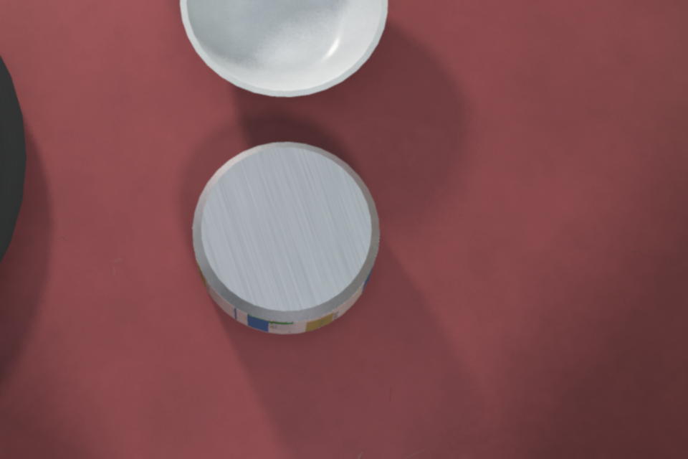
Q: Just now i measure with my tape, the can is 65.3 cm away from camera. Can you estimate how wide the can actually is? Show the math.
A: Depth = 65.3 cm (your figure)
Edge pixels: (193, 238), (378, 238)
Span in the image = 378 - 193 = 185 px
Focal length ≈ 1450 px
Real span = depth · span in the image / focal length = 65.3 · 185 / 1450 = 8.3 cm
